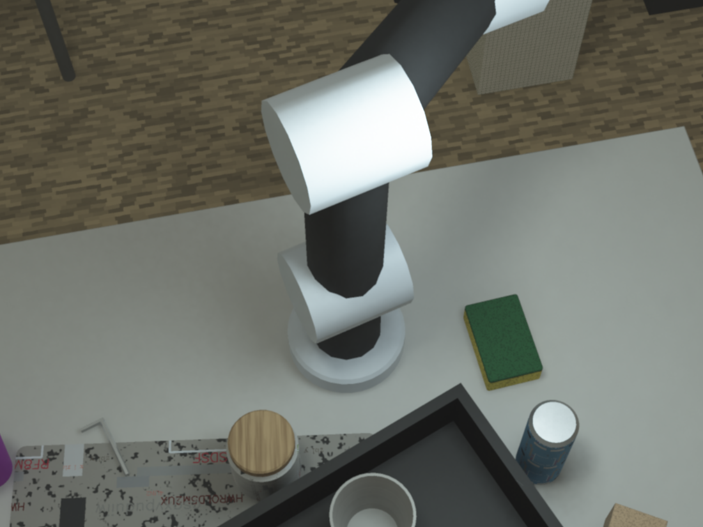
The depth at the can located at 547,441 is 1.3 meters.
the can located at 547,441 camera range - 1.3 meters
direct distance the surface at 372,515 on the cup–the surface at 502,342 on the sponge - 0.26 meters
